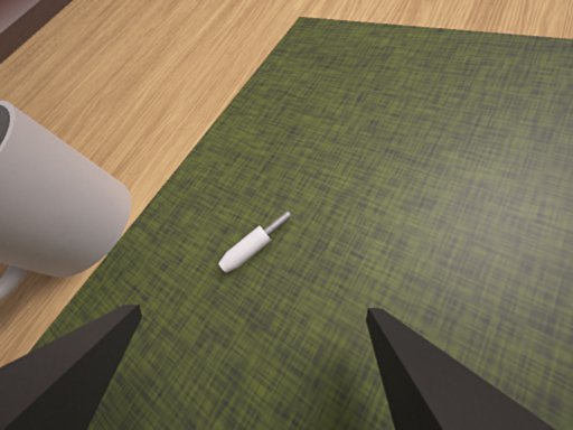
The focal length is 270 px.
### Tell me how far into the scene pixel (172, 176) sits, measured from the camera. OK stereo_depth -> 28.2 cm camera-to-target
28.2 cm.

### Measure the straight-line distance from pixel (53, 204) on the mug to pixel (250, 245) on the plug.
About 15.1 cm.

